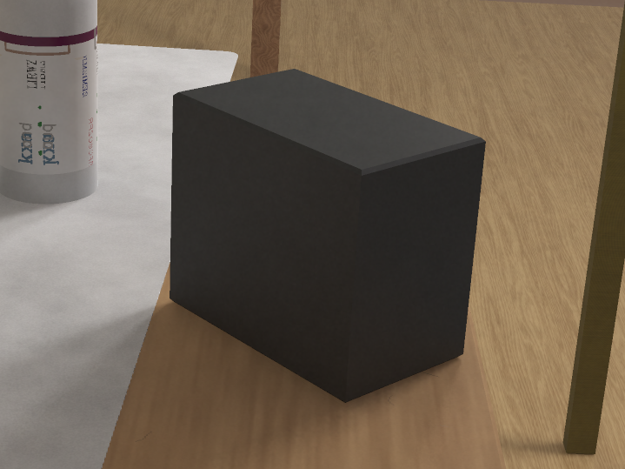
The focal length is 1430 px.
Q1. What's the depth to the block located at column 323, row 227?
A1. 50.2 cm

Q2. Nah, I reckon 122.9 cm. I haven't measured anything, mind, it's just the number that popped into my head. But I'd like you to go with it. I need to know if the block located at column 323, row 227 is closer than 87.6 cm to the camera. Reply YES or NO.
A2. YES

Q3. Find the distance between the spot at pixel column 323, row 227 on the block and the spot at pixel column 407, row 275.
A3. 3.7 cm

